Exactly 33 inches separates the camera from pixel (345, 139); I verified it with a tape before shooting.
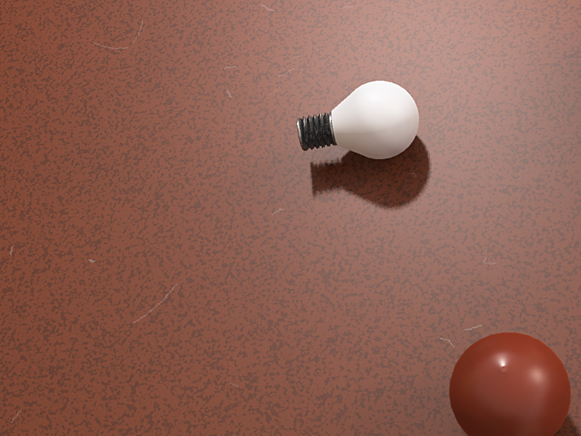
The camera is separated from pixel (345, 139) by 33 inches.
